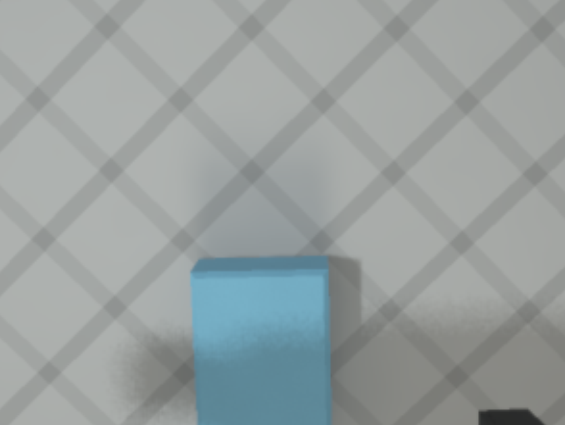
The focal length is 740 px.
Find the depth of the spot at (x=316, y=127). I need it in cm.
Looks like 20.9 cm.
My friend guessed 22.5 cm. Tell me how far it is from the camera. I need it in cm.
Roughly 20.9 cm.
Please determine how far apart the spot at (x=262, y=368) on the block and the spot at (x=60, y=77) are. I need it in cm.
About 9.9 cm apart.
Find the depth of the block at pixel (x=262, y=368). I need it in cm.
20.1 cm, roughly.
